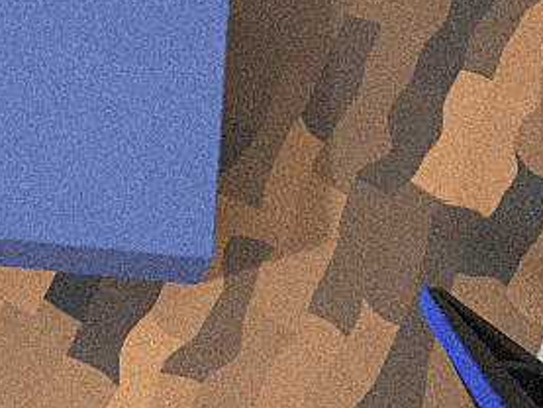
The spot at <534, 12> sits 0.389 m from the camera.
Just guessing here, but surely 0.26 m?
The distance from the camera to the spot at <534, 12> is 0.389 m.
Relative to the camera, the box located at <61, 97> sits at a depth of 0.284 m.
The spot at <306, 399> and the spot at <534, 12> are 0.197 m apart.
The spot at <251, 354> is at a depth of 0.327 m.
